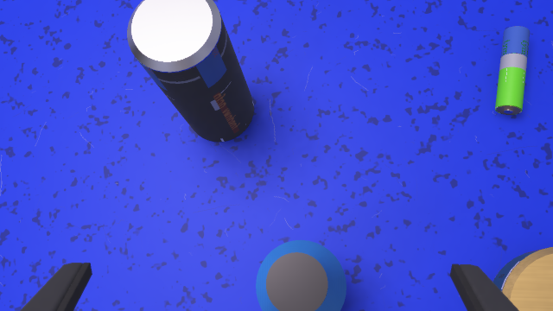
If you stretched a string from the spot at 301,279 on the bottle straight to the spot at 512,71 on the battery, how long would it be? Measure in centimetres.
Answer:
about 23.6 centimeters
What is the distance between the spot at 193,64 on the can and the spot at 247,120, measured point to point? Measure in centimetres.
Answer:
about 11.7 centimeters
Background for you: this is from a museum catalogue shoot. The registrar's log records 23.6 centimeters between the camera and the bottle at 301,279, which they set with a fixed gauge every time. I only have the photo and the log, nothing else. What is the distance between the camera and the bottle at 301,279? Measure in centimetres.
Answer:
23.6 centimeters
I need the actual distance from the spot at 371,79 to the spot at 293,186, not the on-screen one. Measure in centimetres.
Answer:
about 10.2 centimeters
